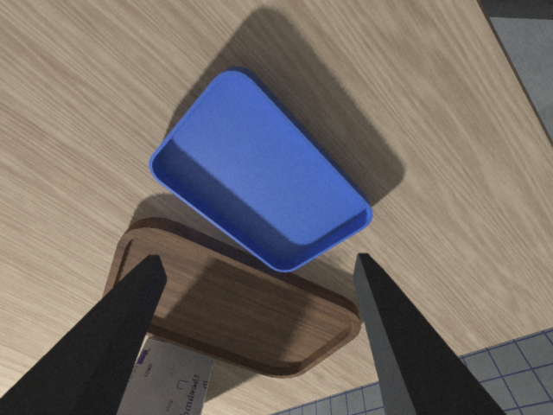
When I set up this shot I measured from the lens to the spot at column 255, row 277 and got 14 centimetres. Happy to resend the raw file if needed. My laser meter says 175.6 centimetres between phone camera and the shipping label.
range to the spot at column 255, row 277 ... 14 centimetres
